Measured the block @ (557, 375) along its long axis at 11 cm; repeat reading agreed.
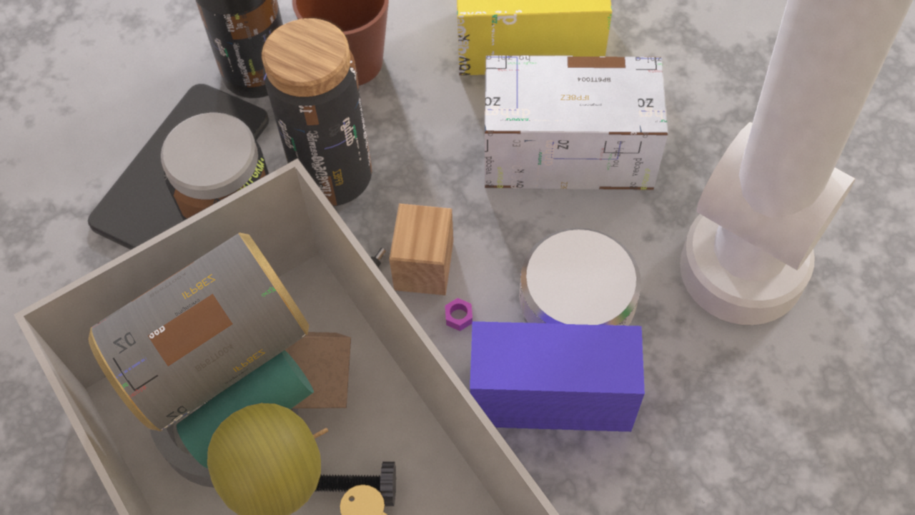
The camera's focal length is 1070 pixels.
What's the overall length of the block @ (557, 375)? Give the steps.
Actual size = 11.0 cm (from the question)
Answer: 11.0 cm
